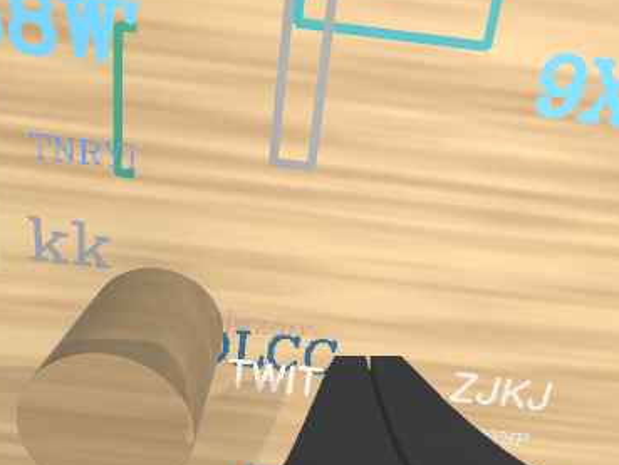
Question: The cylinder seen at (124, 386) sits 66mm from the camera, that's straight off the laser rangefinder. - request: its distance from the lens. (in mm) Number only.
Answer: 66

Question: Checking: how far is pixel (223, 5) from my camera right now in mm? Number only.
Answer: 73

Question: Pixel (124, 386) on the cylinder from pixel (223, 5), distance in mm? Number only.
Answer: 50

